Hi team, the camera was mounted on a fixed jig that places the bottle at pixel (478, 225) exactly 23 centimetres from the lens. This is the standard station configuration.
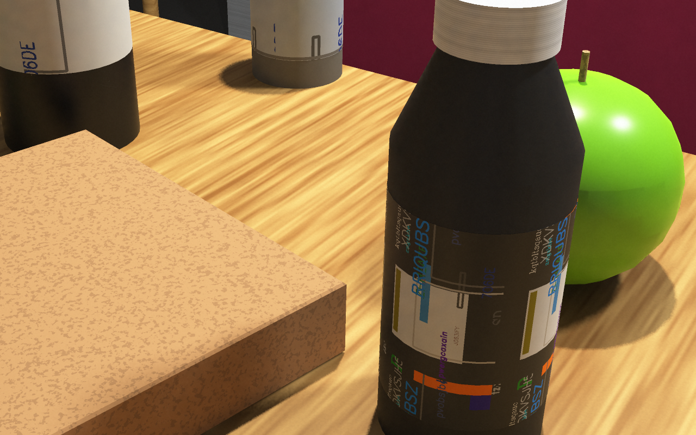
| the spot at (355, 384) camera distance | 30 centimetres. |
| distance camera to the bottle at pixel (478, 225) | 23 centimetres. |
